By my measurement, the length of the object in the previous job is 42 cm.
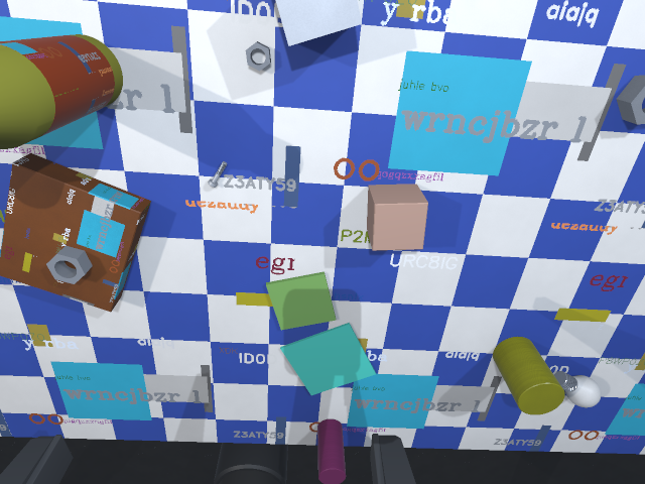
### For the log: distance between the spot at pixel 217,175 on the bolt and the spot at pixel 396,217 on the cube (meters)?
approximately 0.146 meters

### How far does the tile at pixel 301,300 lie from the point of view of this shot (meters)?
approximately 0.398 meters

